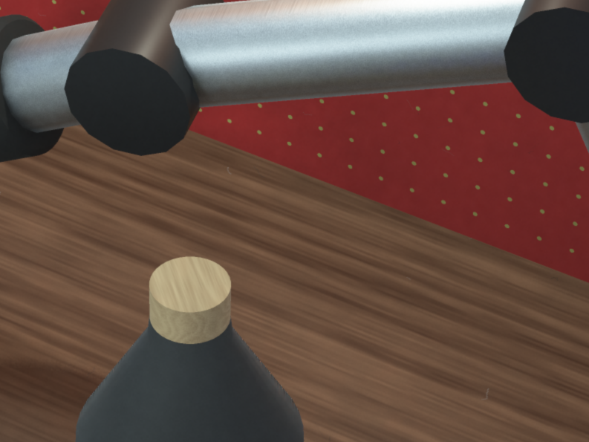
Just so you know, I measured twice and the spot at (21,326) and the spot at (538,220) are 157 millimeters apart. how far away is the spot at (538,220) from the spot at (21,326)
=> 157 millimeters
